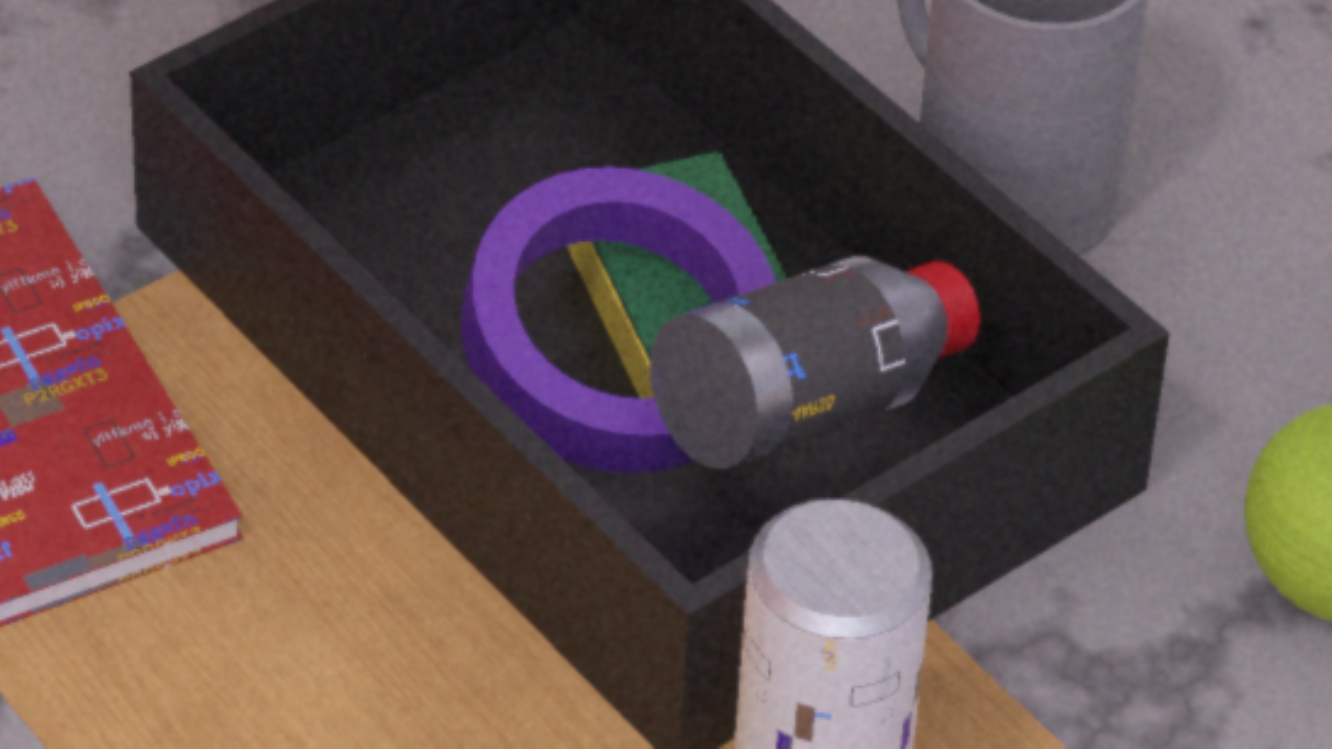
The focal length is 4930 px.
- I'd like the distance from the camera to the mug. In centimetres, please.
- 166 centimeters.
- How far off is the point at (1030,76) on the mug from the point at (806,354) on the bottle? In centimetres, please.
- 16 centimeters.
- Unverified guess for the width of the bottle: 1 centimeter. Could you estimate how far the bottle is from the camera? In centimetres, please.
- 155 centimeters.
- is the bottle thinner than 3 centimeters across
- Nope.
